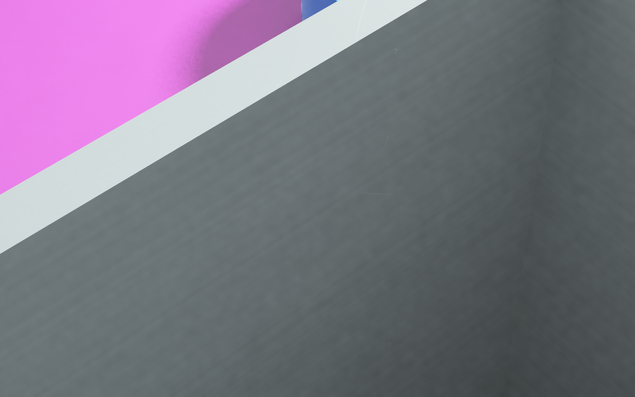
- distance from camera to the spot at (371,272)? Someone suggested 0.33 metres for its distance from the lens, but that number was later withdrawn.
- 0.292 metres.
